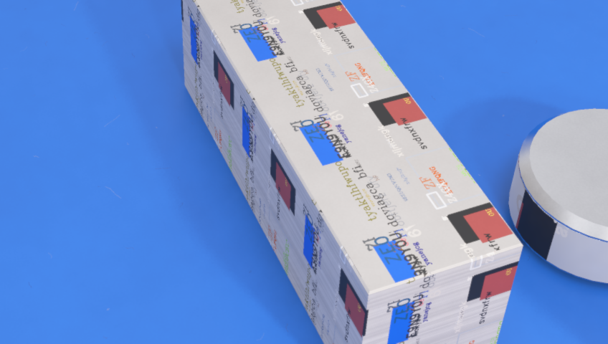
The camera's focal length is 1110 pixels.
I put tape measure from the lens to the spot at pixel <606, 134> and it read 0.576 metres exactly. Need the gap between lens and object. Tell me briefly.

0.576 metres, going by the figure you gave.

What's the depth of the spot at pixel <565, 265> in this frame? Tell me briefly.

It's 0.551 metres away.

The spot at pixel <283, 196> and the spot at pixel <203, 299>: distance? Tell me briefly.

Straight line: 0.066 metres.

